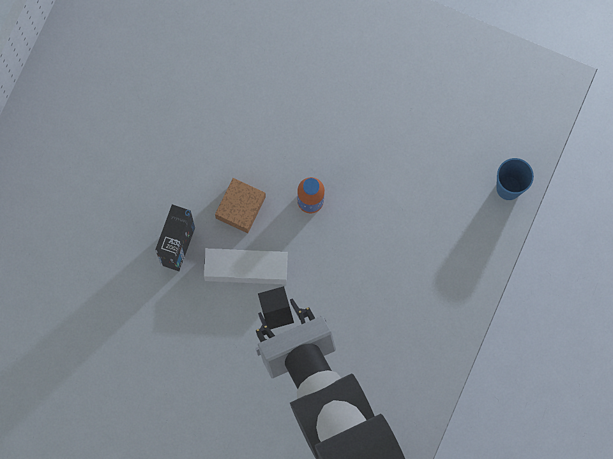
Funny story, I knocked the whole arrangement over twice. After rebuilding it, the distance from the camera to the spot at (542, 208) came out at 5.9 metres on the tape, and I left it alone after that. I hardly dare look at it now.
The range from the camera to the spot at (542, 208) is 5.9 metres.
